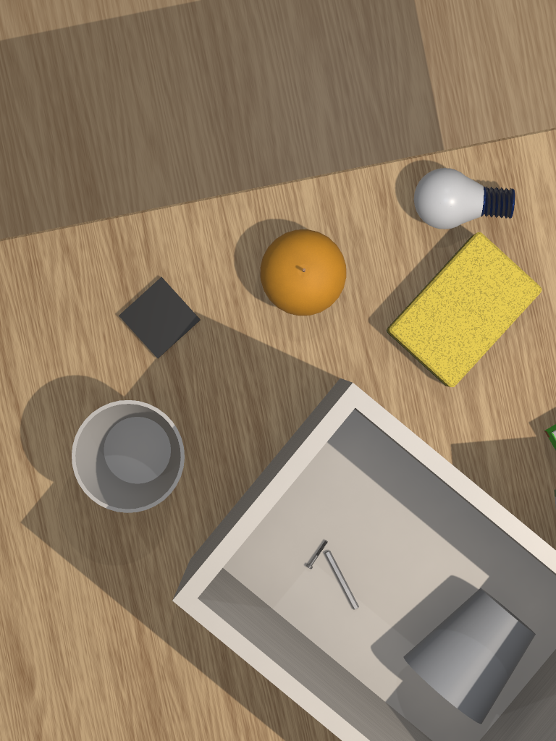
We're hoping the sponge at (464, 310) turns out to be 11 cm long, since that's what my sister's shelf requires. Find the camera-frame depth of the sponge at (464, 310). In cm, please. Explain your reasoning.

True size ≈ 11.3 cm
Edge pixels: (417, 360), (510, 259)
Size in pixels = sqrt((510 - 417)^2 + (360 - 259)^2) = 137 px
Focal length ≈ 1530 px
Depth = focal length * true size / size in pixels = 1530 * 11.3 / 137 = 126.2 cm
